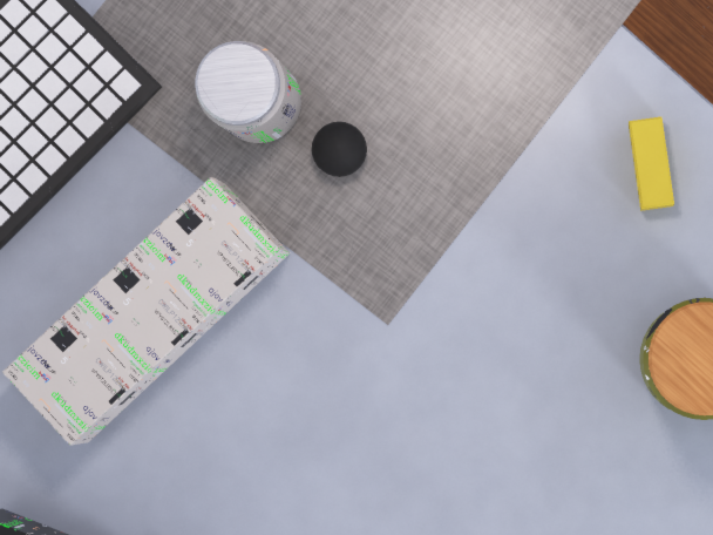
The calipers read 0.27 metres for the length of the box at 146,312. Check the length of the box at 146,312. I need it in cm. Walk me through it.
Physical size = 27.0 cm (given)
There's nothing to calculate: the length is 27.0 cm.
